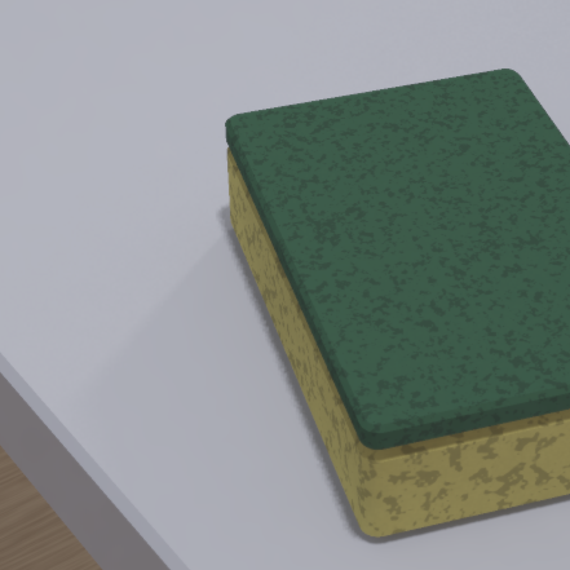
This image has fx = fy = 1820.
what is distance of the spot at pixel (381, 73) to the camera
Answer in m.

Roughly 0.458m

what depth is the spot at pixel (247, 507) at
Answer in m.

Roughly 0.341m

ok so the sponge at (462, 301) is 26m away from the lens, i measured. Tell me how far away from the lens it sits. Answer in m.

I think there's been a mix-up: it looks like 0.341m, not 26m.

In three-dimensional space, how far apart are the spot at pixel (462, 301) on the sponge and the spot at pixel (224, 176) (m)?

Roughly 0.1m

